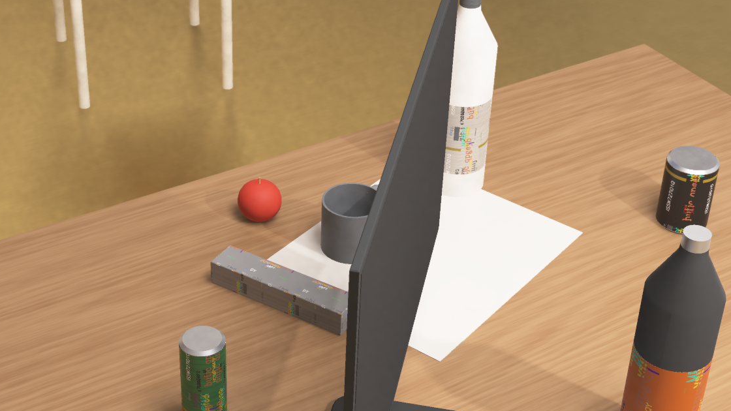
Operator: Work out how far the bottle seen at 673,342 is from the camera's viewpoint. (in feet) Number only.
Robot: 5
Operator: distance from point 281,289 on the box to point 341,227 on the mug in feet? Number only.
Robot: 0.4
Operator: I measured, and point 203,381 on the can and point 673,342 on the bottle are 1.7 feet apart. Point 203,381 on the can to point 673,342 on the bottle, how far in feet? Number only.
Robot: 1.7
